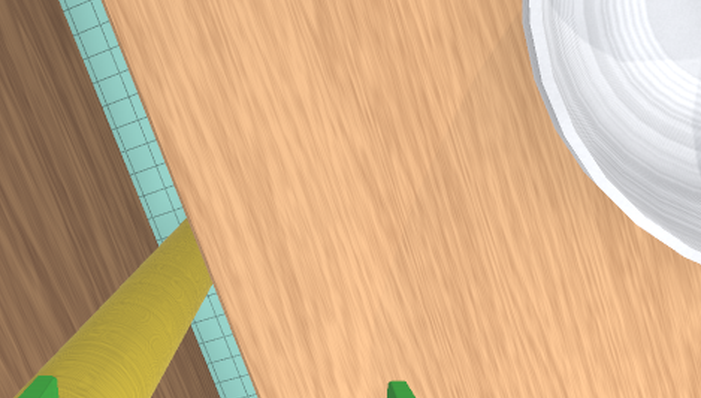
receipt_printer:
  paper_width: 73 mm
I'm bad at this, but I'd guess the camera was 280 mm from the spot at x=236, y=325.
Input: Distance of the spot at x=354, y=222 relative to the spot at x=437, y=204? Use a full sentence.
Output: A string stretched from the spot at x=437, y=204 to the spot at x=354, y=222 would measure 33 mm.
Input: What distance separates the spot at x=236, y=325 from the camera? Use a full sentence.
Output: The distance from the camera to the spot at x=236, y=325 is 231 mm.
